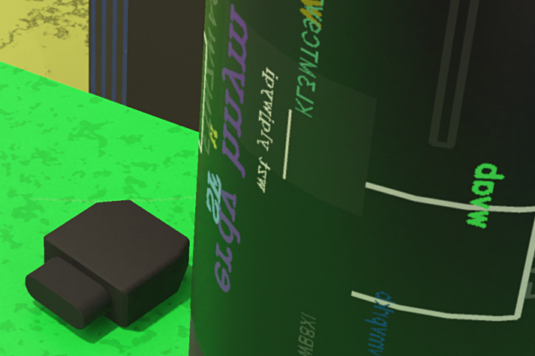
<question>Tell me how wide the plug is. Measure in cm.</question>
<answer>roughly 2.5 cm</answer>
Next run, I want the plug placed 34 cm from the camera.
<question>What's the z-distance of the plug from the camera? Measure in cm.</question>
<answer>roughly 36.3 cm</answer>
